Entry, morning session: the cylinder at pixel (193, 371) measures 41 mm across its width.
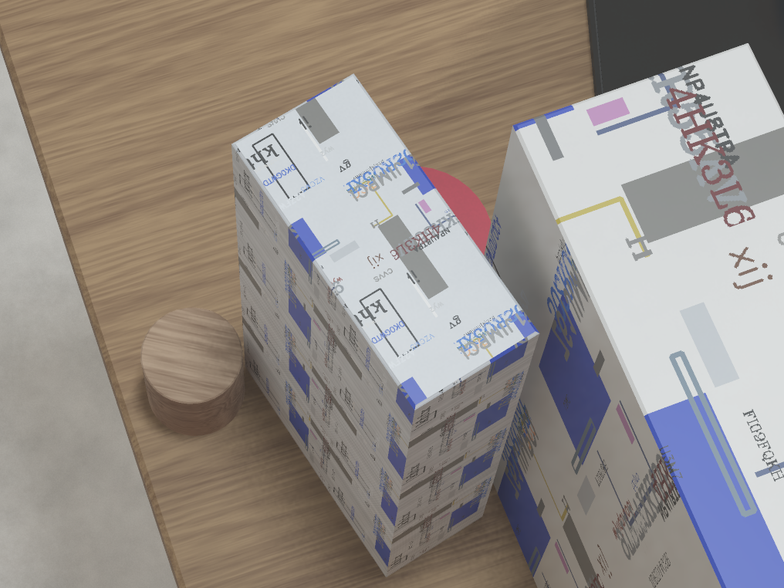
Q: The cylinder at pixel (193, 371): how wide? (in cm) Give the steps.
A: Real size = 4.1 cm (given)
Answer: 4.1 cm
